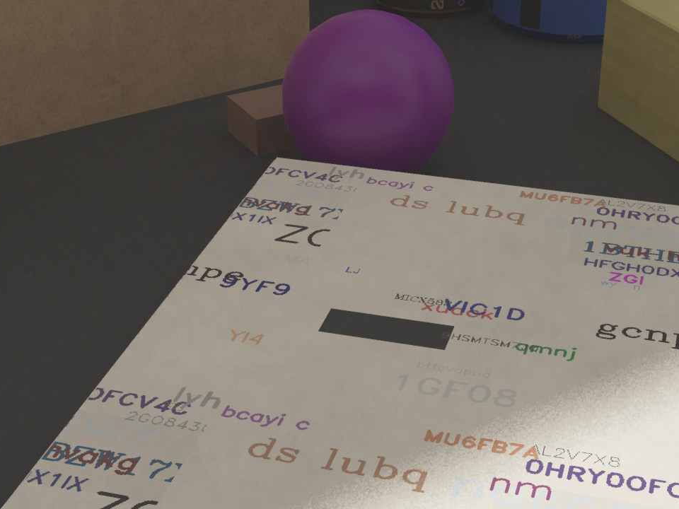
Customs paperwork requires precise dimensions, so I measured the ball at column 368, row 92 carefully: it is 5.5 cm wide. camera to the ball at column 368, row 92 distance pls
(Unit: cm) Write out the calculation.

True span ≈ 5.5 cm (given)
Opposite edges: (283, 78), (453, 98)
Span in the image = √((453 − 283)² + (98 − 78)²) = 171 px
Focal length ≈ 1370 px
Depth = focal length × true span / span in the image = 1370 × 5.5 / 171 = 44.1 cm
